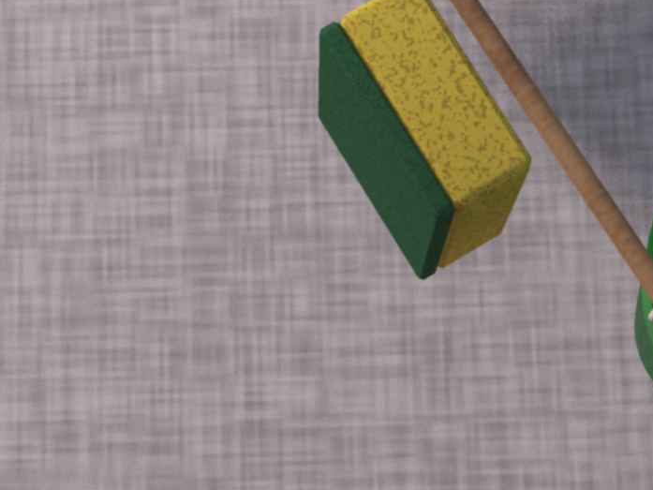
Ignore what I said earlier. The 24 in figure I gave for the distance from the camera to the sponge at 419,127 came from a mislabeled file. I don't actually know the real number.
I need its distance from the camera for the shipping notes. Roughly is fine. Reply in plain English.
The camera is separated from the sponge at 419,127 by 23 in.
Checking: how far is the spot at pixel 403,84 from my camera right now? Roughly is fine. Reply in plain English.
The spot at pixel 403,84 is at a depth of 23 in.
